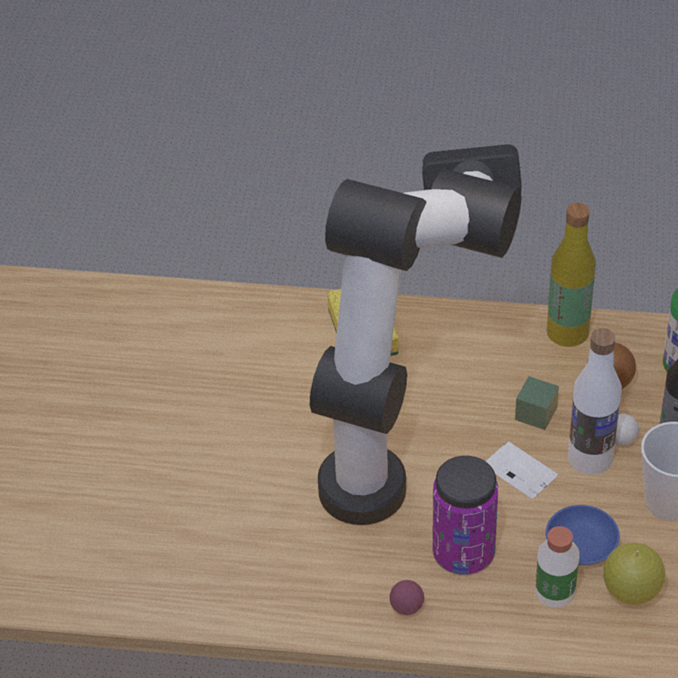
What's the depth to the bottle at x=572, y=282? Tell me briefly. 2.51 m, roughly.
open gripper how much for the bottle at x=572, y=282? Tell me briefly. I'd estimate 0.06 m.
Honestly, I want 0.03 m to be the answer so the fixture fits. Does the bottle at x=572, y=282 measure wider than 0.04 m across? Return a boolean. true
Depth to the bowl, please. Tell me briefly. 2.38 m or so.
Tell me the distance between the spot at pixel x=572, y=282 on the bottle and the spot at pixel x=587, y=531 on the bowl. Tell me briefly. They're about 0.35 m apart.
